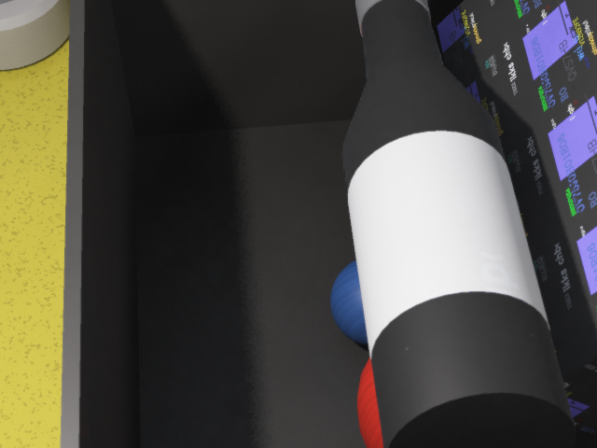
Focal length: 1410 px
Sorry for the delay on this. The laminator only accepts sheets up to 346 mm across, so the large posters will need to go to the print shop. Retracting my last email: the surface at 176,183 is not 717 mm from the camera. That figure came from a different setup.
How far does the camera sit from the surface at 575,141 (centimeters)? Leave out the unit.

52.8

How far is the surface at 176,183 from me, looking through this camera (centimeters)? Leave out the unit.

68.3

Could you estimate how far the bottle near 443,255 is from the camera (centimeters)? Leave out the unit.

45.5

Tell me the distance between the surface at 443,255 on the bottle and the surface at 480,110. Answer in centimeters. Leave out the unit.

8.2

